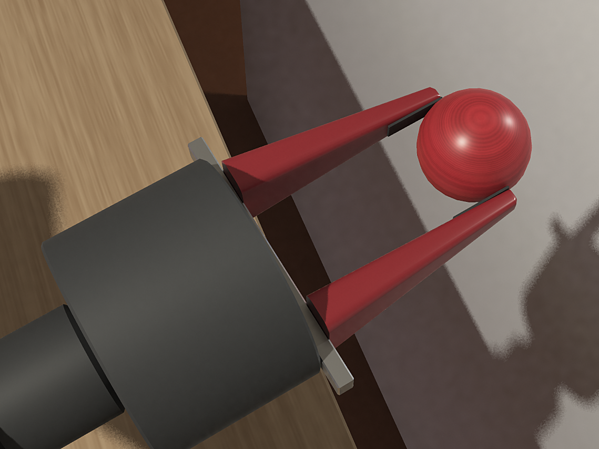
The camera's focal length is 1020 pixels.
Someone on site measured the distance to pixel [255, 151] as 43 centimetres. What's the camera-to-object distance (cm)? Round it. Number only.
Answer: 43
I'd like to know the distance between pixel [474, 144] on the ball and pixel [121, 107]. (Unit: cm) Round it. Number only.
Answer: 55
